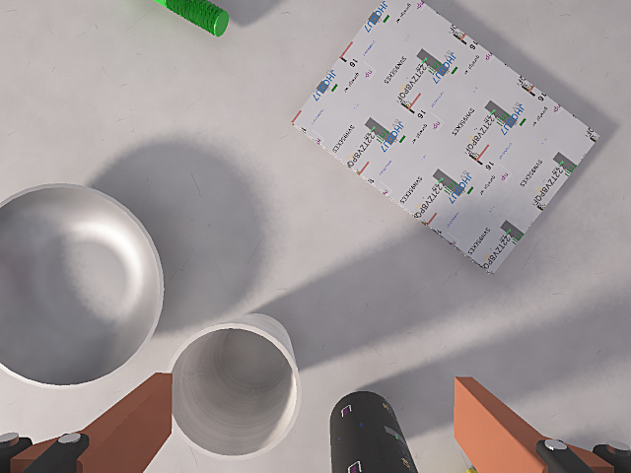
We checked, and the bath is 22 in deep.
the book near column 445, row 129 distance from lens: 12 in.
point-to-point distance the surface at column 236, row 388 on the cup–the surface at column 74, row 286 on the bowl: 6.1 in.
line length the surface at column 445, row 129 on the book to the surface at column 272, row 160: 5.4 in.
